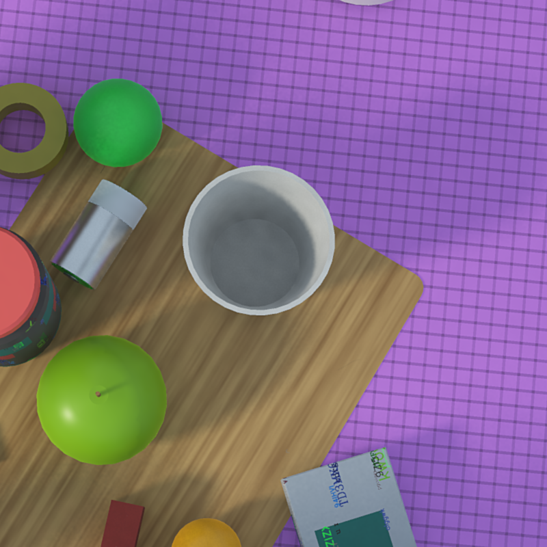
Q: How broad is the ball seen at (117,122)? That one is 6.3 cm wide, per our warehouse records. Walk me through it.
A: Physical size = 6.3 cm (given)
No estimate is needed, so the answer is 6.3 cm.
